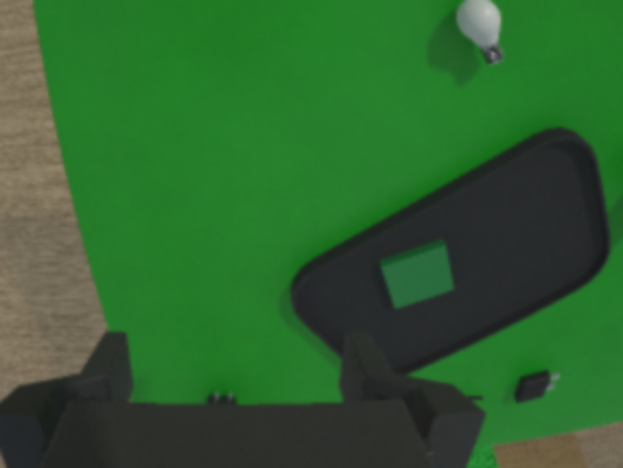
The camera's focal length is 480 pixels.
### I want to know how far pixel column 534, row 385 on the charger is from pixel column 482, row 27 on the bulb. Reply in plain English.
It comes to 40.5 cm.

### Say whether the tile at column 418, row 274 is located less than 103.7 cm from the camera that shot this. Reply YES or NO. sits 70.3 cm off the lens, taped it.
YES.

